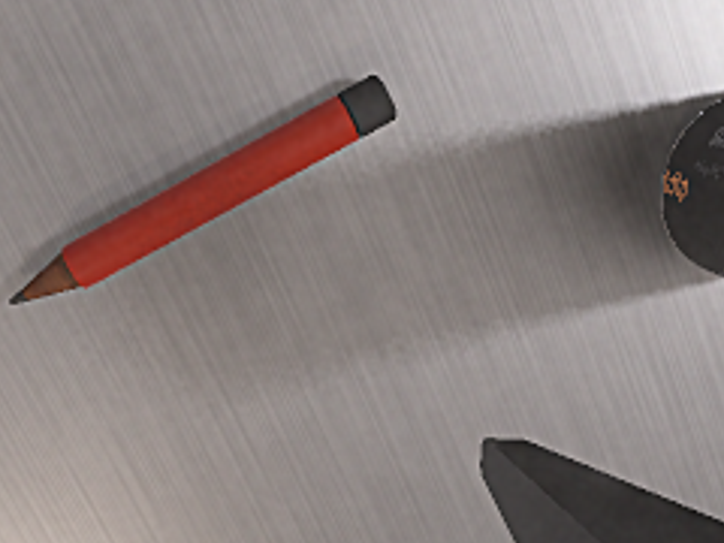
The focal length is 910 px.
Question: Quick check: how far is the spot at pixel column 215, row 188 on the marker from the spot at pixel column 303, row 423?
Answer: Approximately 7.9 cm.

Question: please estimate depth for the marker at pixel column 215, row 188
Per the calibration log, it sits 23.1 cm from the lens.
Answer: 23.1 cm.

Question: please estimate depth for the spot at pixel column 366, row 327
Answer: Approximately 25.9 cm.

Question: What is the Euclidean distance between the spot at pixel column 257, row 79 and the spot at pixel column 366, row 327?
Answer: Approximately 7.4 cm.

